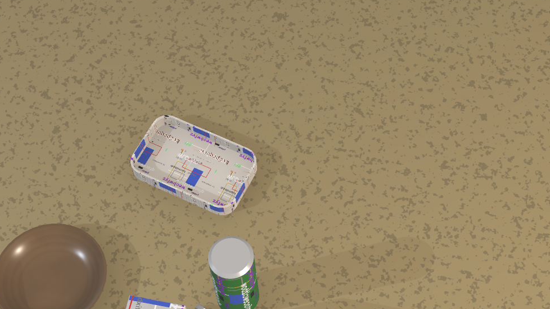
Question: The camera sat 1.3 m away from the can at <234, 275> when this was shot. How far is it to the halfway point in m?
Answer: 0.65 m

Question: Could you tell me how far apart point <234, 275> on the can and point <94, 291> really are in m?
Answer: Approx. 0.23 m

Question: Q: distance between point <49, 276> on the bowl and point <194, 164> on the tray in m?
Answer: Approx. 0.25 m

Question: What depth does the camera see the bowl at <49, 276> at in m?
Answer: Approx. 1.45 m

